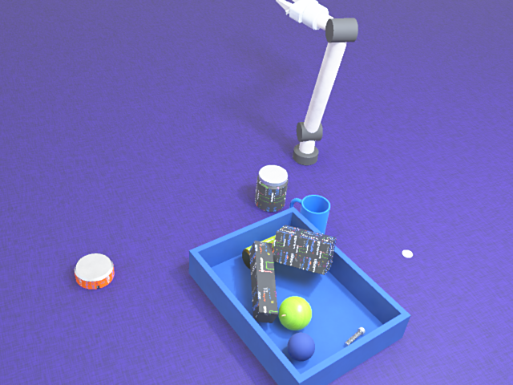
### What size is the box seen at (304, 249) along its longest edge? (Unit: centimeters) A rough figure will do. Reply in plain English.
The true length of the box seen at (304, 249), not its pixel size, is 13 cm.

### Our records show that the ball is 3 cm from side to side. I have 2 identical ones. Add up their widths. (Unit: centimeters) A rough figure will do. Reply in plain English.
That comes to 6 cm.

